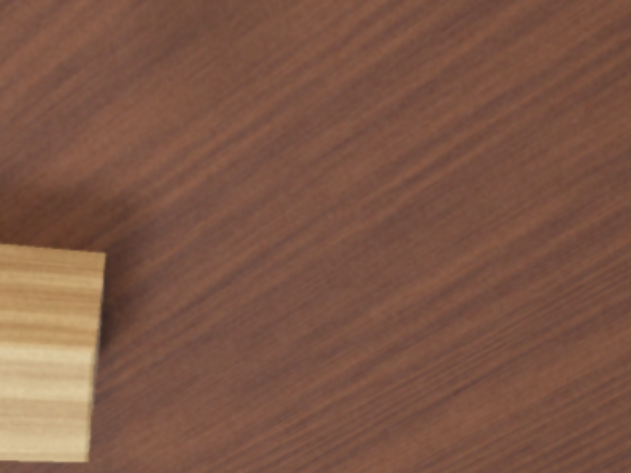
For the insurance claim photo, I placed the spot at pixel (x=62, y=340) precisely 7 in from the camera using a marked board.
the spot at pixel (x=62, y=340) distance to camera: 7 in
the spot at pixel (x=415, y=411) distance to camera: 10 in
